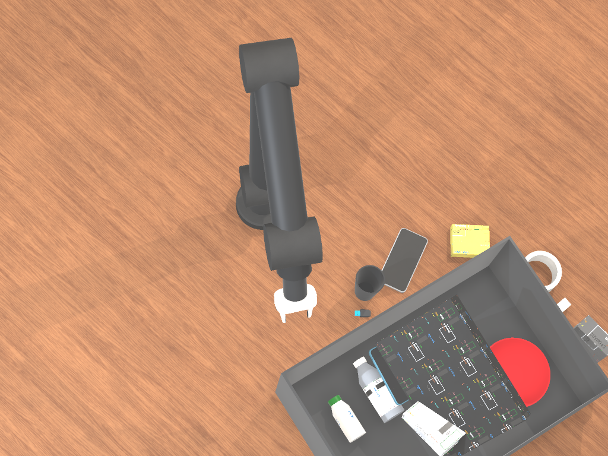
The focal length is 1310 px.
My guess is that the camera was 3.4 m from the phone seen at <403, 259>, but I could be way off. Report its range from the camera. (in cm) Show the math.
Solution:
Real span: about 14.8 cm
Endpoints: (390, 287), (415, 233)
Span in the image = sqrt((415 - 390)^2 + (287 - 233)^2) = 60 px
Depth = focal length * real span / span in the image = 1310 * 14.8 / 60 = 323.1 cm
